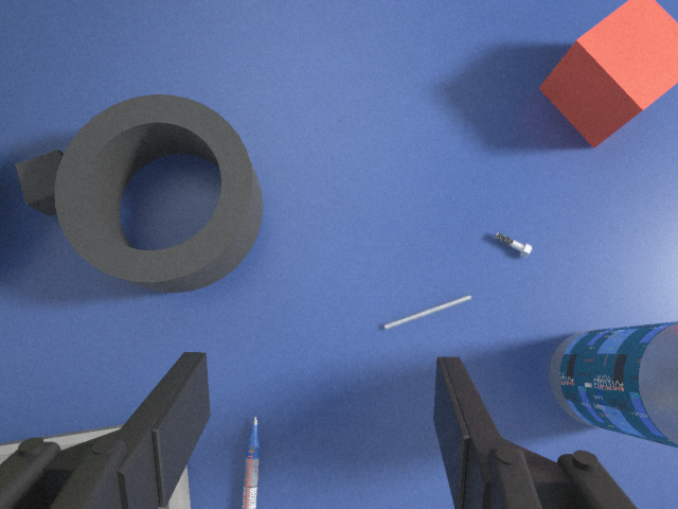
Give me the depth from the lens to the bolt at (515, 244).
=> Roughly 34 cm
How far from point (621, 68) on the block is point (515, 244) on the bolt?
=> Roughly 12 cm
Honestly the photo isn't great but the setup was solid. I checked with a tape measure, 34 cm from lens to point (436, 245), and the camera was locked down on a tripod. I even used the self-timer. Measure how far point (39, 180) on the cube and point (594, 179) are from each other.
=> Roughly 35 cm
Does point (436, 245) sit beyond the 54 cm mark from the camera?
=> Nope
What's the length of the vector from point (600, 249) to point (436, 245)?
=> Roughly 11 cm
